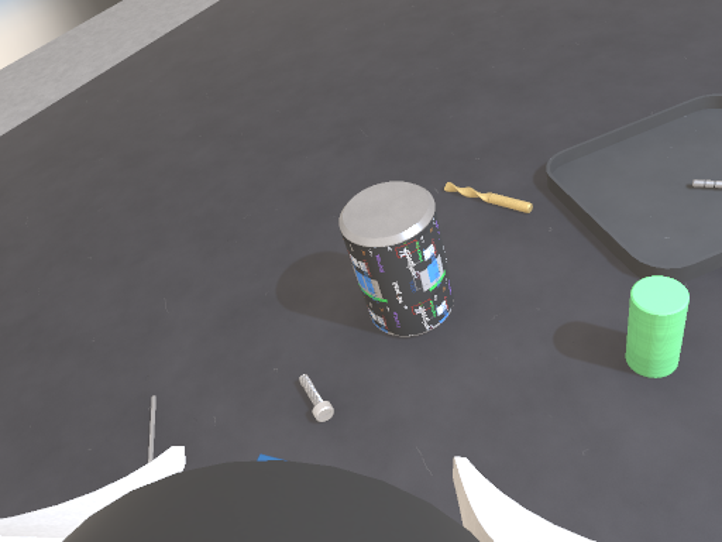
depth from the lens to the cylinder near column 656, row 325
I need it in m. That's 0.401 m.
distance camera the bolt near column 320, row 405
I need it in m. 0.472 m or so.
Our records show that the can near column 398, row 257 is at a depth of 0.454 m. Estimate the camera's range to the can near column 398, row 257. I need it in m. The camera is 0.454 m from the can near column 398, row 257.
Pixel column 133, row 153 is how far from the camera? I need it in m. The camera is 0.874 m from pixel column 133, row 153.
